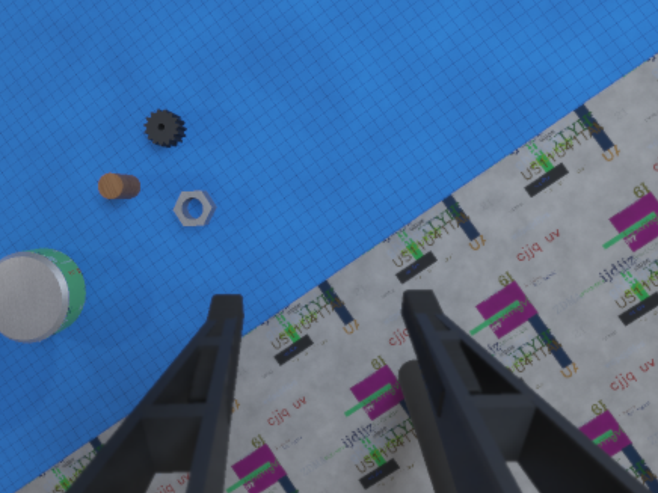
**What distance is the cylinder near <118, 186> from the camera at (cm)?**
36.7 centimeters

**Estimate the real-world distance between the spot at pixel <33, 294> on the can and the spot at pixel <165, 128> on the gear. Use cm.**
19.3 centimeters

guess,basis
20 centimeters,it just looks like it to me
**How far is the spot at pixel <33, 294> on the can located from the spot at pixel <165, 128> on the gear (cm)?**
19.3 centimeters

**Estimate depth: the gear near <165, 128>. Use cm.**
37.4 centimeters

